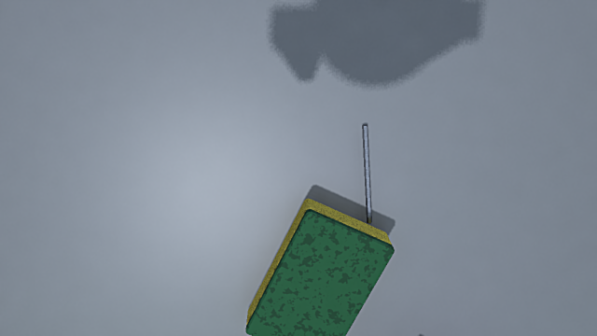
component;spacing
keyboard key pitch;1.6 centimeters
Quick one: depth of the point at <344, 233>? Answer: Estimated at 30.2 centimeters.
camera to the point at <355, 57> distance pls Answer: Somewhere near 29.7 centimeters.
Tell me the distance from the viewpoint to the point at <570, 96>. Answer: I'd say 30.8 centimeters.
